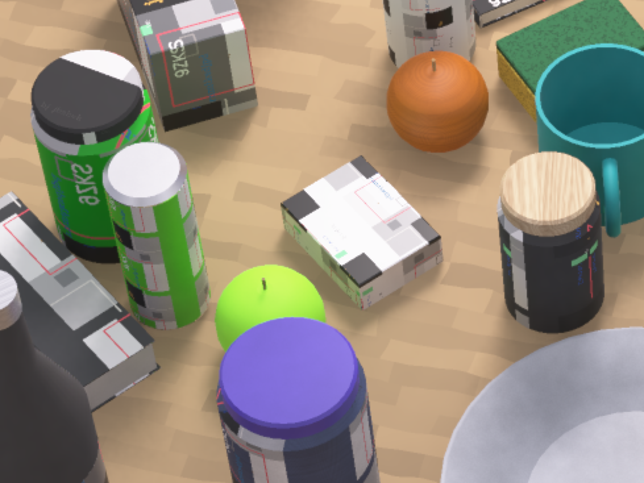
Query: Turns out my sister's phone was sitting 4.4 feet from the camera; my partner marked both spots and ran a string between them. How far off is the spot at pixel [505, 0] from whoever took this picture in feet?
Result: About 7.9 feet.
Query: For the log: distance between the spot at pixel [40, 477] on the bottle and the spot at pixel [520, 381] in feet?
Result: About 1.2 feet.
